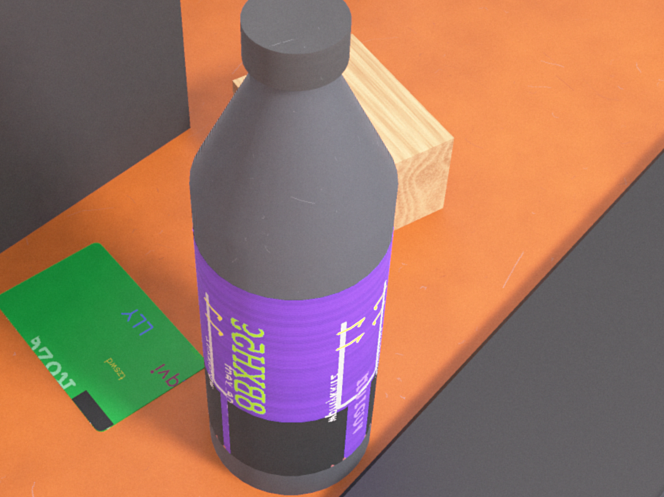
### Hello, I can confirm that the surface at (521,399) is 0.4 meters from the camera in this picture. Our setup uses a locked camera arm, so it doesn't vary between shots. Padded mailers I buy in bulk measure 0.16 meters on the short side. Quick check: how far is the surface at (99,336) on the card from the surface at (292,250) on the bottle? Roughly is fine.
about 0.15 meters

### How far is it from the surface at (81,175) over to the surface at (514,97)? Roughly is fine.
about 0.19 meters

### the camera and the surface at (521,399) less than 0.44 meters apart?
yes

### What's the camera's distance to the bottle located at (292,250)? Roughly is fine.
about 0.29 meters

